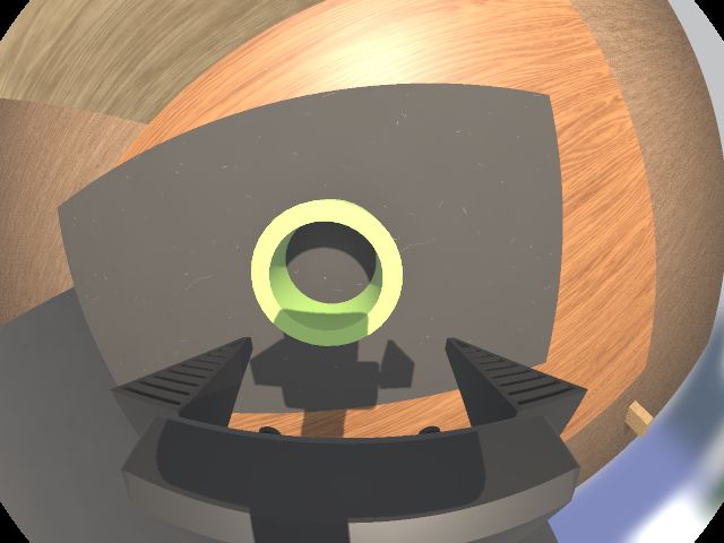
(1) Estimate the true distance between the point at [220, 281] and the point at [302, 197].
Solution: 4.2 inches
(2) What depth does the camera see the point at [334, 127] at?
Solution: 7.4 inches
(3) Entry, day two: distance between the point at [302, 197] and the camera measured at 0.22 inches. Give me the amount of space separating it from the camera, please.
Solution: About 8 inches, going by the photo. Is 0.22 inches a typo?
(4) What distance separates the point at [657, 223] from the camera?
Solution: 36.6 inches
